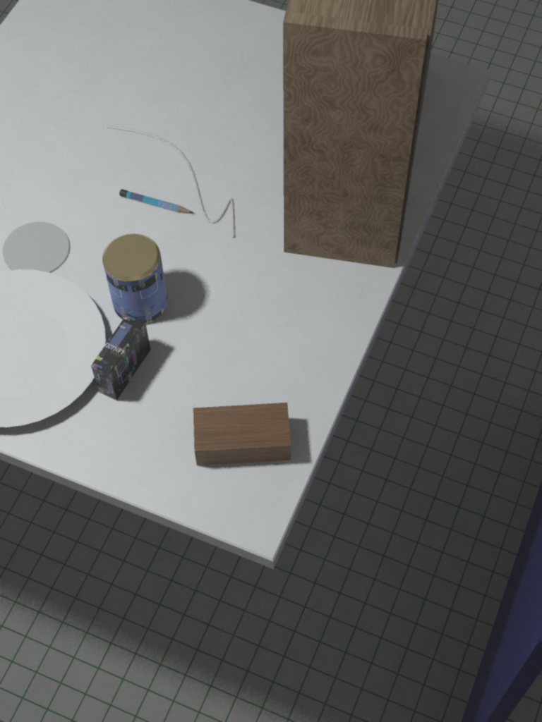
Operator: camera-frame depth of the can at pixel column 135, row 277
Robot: Depth: 1.43 m.
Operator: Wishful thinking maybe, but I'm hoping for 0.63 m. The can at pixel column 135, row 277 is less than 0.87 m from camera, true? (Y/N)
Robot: N
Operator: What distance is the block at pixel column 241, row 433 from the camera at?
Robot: About 1.39 m.
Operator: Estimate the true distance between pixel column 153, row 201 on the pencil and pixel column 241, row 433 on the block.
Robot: Roughly 0.41 m in a straight line.
